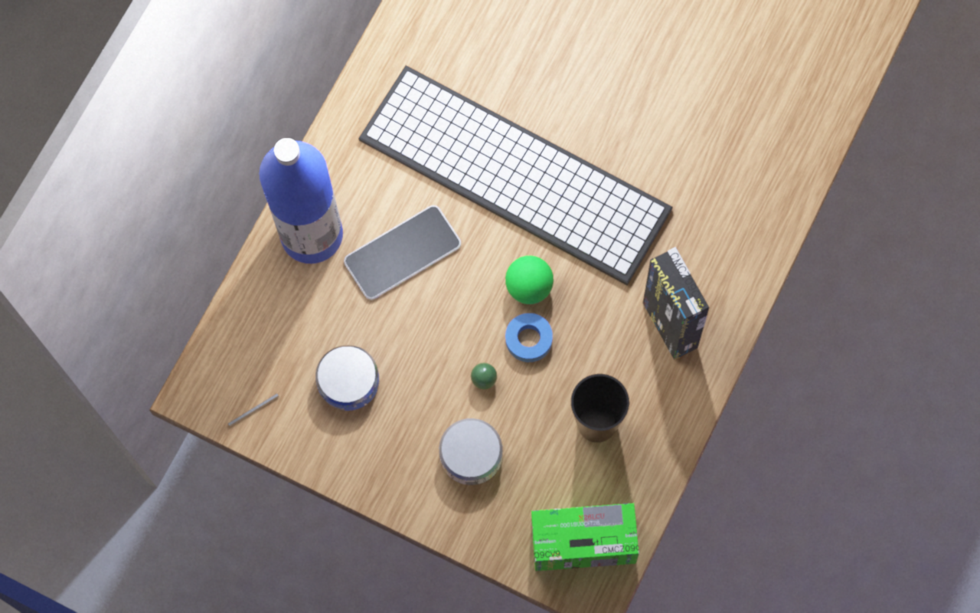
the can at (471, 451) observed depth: 9ft
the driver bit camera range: 9ft
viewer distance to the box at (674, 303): 8ft
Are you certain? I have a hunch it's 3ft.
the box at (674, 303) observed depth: 8ft
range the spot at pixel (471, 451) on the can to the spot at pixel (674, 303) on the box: 1ft
